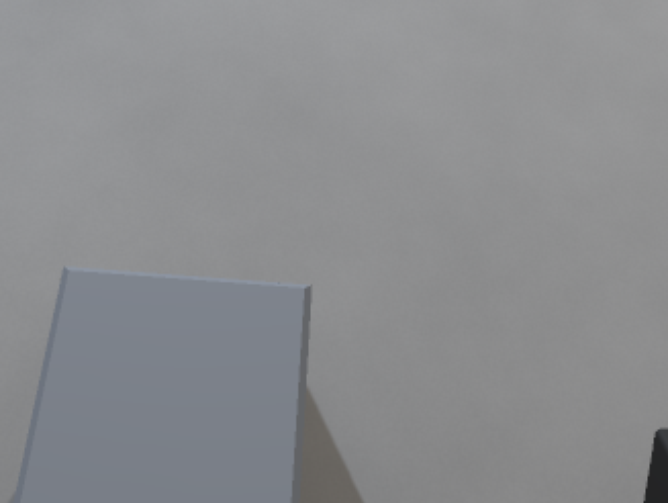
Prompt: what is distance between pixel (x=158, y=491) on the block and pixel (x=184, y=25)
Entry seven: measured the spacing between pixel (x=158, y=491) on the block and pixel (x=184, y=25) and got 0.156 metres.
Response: 0.156 metres

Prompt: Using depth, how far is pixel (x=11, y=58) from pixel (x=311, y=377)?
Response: 0.126 metres

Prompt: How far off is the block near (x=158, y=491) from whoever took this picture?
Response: 0.144 metres

